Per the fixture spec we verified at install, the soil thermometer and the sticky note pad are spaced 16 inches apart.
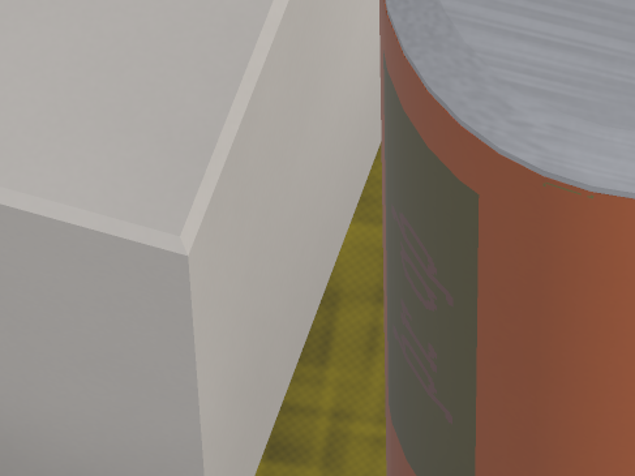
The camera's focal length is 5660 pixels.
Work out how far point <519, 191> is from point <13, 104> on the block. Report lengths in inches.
3.2 inches

